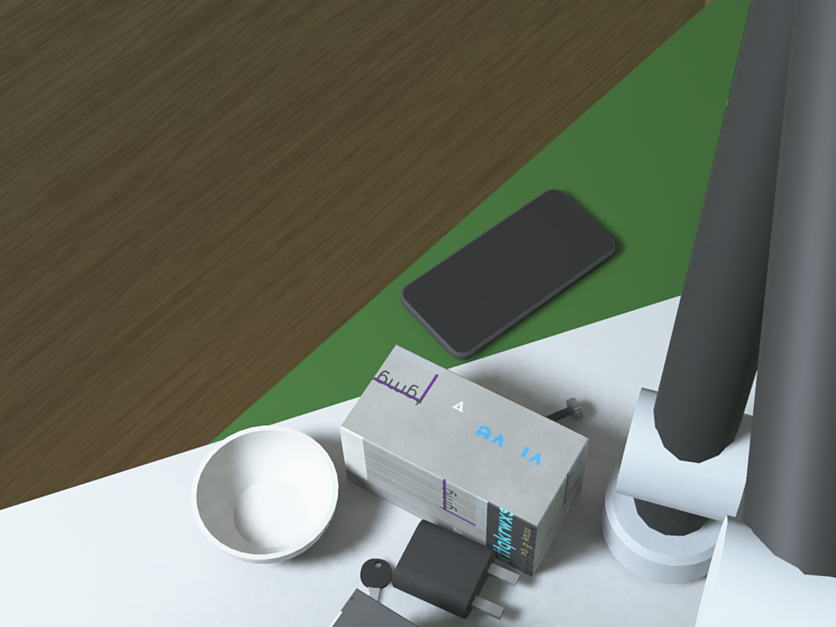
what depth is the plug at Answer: 814 mm.
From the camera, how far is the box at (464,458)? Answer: 801 mm.
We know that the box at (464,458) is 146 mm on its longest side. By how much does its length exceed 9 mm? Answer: 137 mm.
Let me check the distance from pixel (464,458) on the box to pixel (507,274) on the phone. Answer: 188 mm.
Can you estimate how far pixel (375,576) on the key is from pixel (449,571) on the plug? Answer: 50 mm.
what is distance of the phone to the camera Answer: 975 mm.
